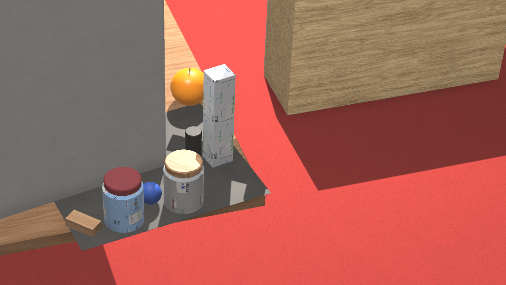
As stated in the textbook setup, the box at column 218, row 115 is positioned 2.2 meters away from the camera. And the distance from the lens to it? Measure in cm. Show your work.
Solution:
Depth ~ 220.0 cm, as given
Answer: 220.0 cm
